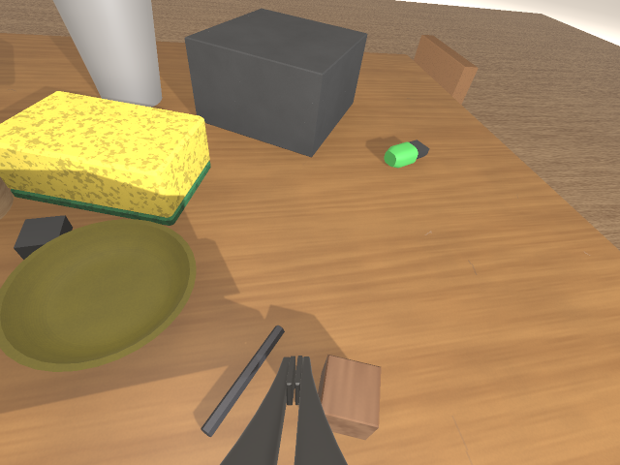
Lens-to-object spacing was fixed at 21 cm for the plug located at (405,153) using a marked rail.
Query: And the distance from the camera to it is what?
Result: 21 cm
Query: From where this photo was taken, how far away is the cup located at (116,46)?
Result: about 19.9 cm
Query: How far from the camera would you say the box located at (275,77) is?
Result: about 18.8 cm
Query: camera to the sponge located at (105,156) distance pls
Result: about 14 cm
